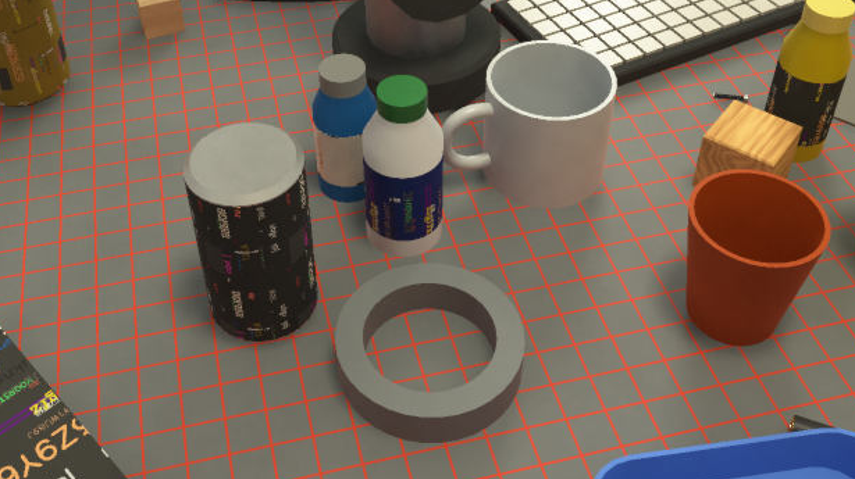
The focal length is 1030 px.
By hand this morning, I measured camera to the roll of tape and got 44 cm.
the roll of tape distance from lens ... 44 cm
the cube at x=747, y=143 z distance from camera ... 54 cm
